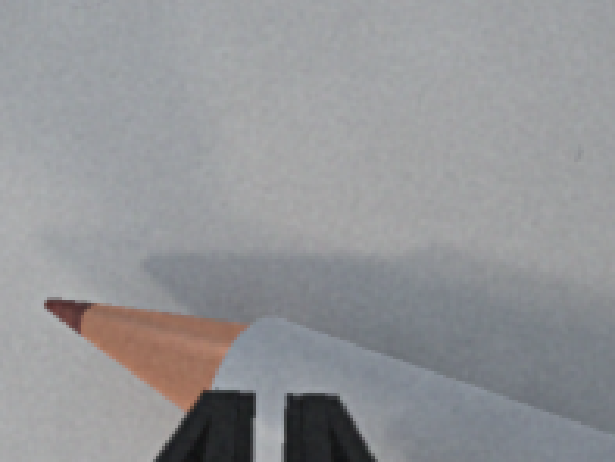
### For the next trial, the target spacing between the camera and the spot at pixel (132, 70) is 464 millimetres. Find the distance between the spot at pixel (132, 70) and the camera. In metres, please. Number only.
0.175

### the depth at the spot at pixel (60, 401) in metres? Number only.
0.165

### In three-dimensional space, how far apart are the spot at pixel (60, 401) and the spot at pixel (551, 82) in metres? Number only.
0.088

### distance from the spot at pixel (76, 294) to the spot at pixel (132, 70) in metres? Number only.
0.038

